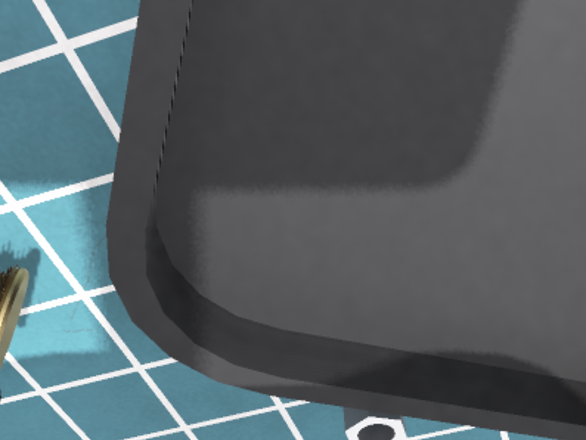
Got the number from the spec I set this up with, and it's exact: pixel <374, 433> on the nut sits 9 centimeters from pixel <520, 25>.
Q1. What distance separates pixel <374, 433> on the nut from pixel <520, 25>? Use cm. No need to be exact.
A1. No need to estimate: it's 9 centimeters.

